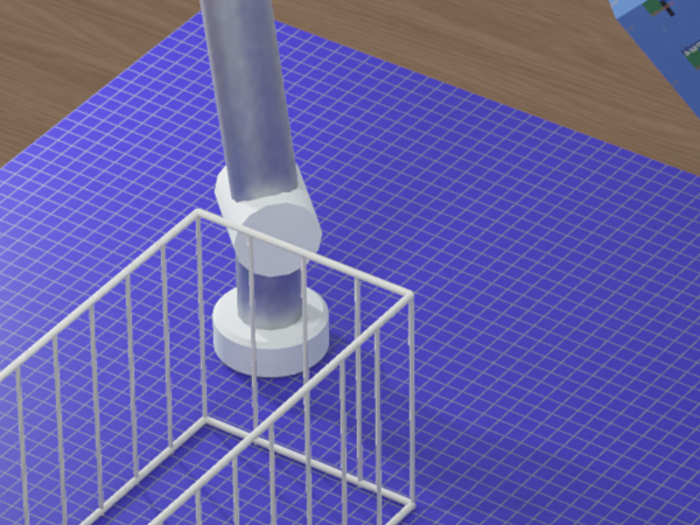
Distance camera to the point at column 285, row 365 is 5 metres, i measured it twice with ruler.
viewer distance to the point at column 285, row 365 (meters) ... 5
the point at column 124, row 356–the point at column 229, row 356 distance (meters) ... 0.1
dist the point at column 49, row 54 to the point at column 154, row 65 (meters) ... 1.66
